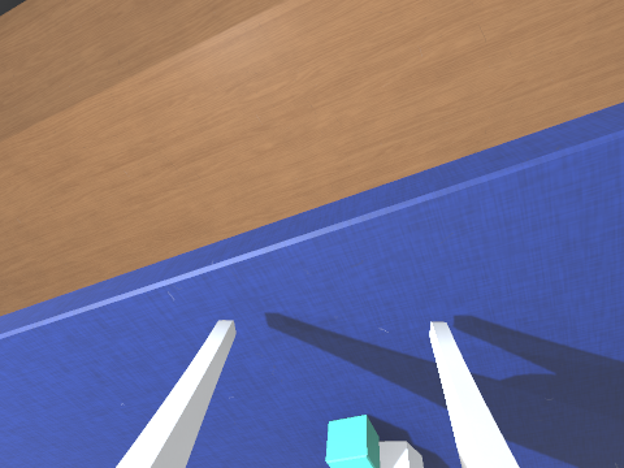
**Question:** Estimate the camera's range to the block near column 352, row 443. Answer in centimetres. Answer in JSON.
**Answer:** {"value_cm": 21.8}

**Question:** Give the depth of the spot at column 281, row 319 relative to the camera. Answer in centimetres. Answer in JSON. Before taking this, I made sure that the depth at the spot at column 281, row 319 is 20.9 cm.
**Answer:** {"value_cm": 20.9}

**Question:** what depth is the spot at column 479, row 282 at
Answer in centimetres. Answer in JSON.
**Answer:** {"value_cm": 17.9}

